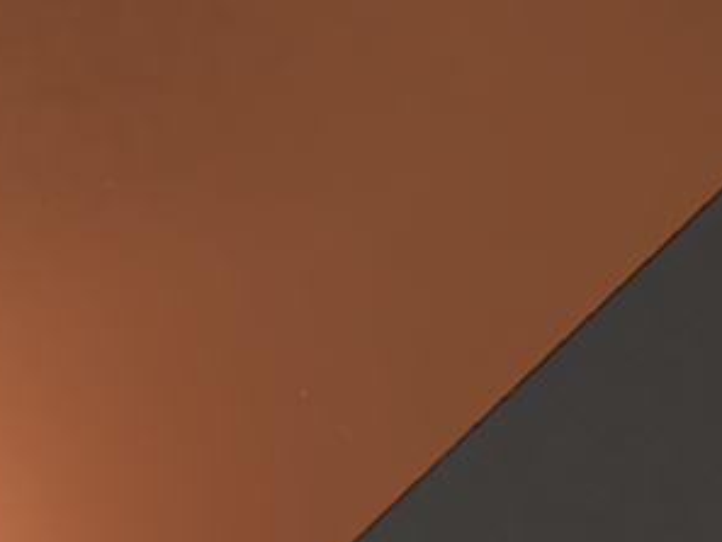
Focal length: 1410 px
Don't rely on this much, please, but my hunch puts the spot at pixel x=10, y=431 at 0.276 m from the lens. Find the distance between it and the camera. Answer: 0.377 m
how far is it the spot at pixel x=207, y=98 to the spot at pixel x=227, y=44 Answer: 0.015 m
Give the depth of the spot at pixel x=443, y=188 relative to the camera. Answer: 0.38 m
